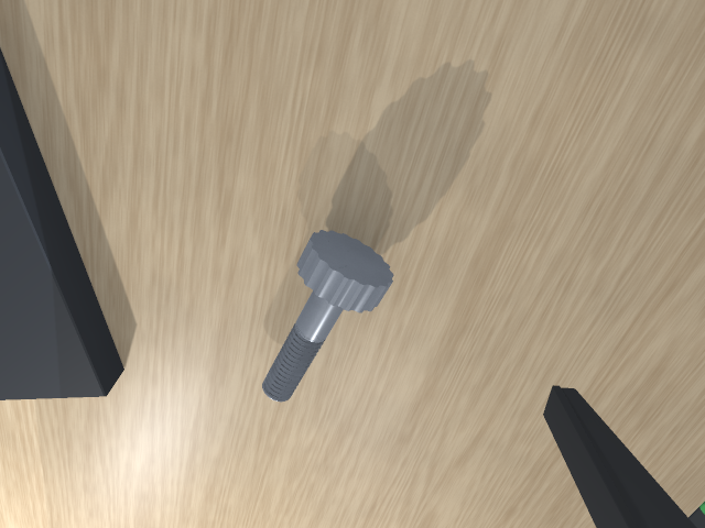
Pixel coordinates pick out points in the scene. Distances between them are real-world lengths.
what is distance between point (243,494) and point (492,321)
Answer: About 0.243 m.
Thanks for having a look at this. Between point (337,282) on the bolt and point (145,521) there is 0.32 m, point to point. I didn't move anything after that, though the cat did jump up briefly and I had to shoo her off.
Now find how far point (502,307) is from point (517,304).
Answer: About 0.009 m.
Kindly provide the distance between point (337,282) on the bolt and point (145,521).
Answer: 0.32 m.
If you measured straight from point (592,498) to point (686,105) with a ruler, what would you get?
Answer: About 0.225 m.
